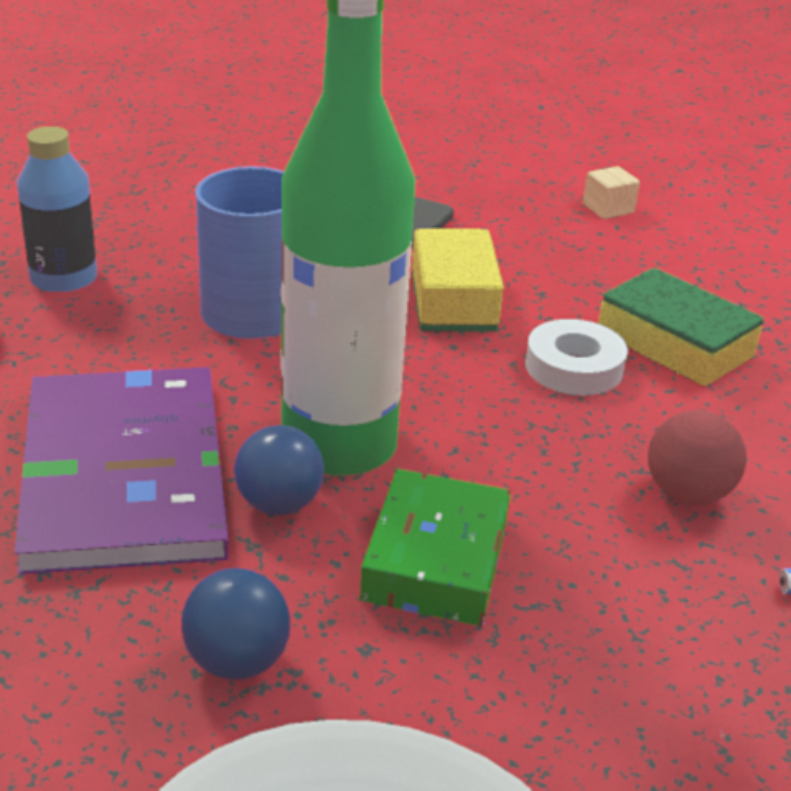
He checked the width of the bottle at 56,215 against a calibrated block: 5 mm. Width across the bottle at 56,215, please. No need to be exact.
About 5 cm, going by the photo. Is 5 mm a typo?
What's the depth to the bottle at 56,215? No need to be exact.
94 cm
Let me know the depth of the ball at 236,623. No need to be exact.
62 cm
